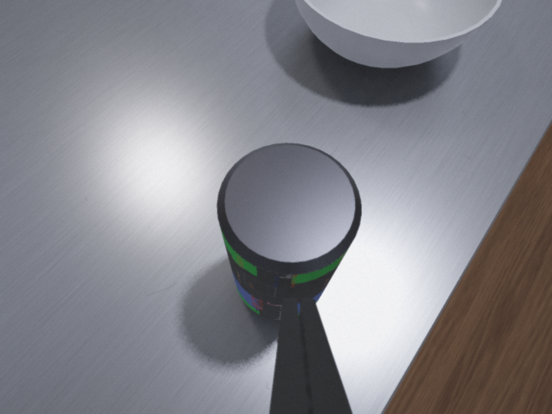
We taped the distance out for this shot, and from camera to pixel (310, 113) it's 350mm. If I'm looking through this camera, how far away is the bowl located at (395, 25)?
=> 395mm
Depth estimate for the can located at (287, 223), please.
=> 170mm
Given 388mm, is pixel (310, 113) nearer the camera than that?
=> Yes
